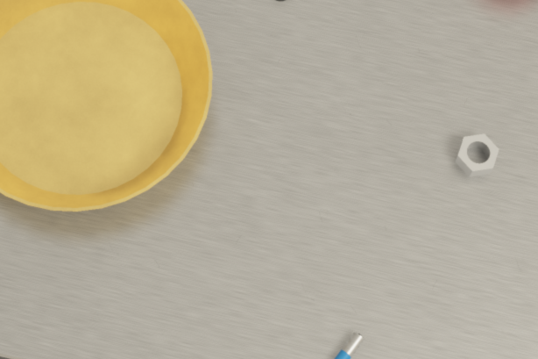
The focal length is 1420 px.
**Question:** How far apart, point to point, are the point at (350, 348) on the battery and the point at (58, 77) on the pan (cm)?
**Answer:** 35.2 centimetres.

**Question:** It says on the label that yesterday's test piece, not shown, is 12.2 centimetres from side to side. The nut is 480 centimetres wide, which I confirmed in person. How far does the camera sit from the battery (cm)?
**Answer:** 117.9 centimetres.

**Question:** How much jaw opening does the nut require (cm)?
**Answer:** Roughly 3.2 centimetres. The 480 centimetres figure must have the wrong number or unit.

